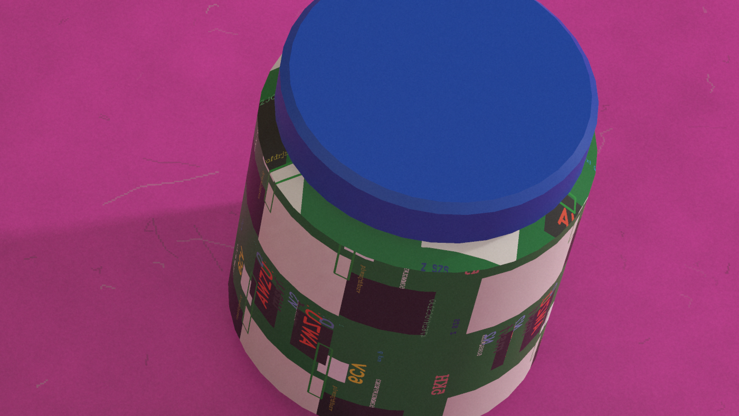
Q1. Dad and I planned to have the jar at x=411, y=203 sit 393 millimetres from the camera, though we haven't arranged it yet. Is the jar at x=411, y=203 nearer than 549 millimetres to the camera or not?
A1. No.

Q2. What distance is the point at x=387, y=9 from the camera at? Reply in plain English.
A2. The range from the camera to the point at x=387, y=9 is 714 millimetres.

